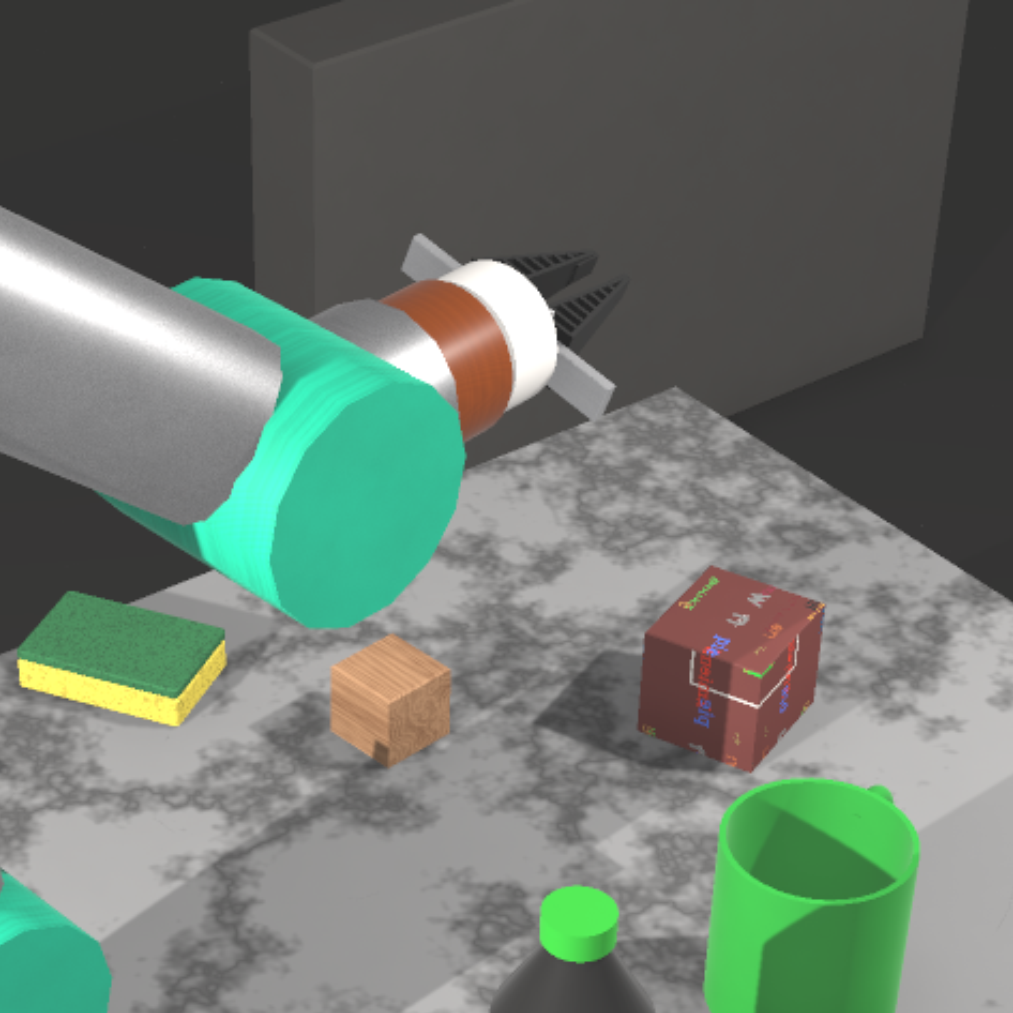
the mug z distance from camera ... 1.29 metres
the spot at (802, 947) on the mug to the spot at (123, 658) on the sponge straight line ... 0.42 metres
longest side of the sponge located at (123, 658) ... 0.1 metres
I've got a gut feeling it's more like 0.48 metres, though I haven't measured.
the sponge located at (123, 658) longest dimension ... 0.1 metres
